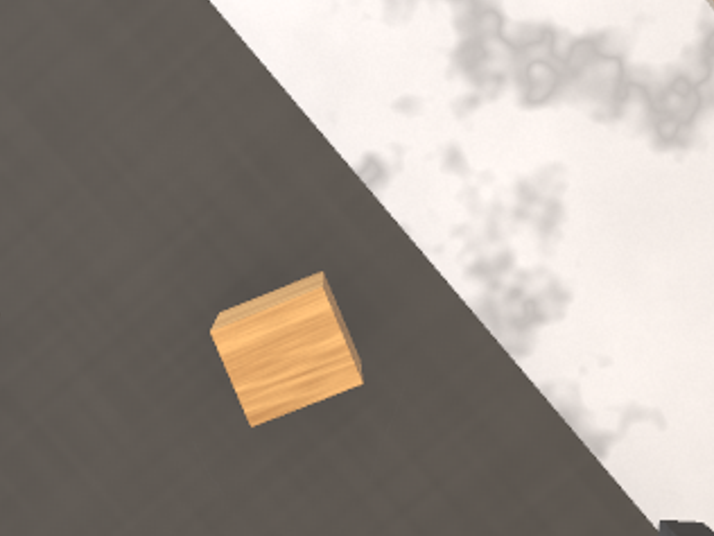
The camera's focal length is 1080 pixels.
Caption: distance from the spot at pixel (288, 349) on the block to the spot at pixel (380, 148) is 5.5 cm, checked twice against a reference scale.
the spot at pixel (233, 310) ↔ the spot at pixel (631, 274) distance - 9.7 cm
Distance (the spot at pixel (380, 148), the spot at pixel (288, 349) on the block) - 5.5 cm
